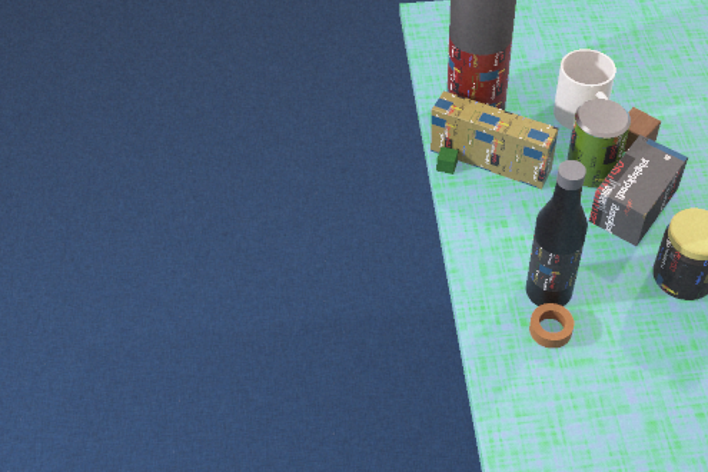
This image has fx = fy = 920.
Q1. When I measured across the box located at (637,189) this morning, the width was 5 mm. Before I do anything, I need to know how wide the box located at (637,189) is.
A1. It looks closer to 81 mm, so I'd double-check that 5 mm.

